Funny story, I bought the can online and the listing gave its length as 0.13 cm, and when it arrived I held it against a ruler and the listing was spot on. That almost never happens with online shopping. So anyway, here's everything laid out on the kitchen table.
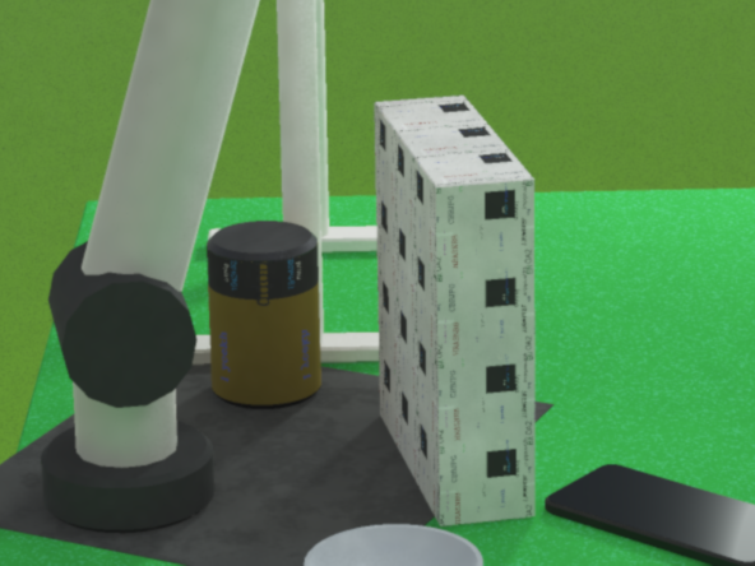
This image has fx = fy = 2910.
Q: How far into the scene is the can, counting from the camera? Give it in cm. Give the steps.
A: 0.13 cm can't be right, so I'll go by the picture.
Actual size ≈ 12.5 cm
Edge pixels: (261, 220), (266, 408)
Size in pixels = sqrt((266 - 261)^2 + (408 - 220)^2) = 188 px
Distance from the camera = focal length * actual size / size in pixels = 2910 * 12.5 / 188 = 193.5 cm
